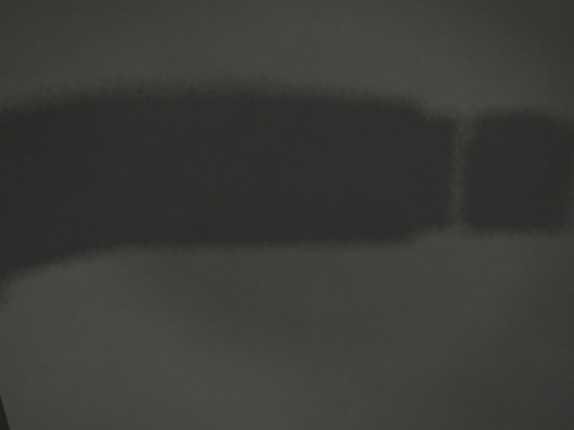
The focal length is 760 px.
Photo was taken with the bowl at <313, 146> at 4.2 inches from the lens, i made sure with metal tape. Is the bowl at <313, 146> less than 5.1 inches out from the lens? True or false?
true
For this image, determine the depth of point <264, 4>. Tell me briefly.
3.8 inches.
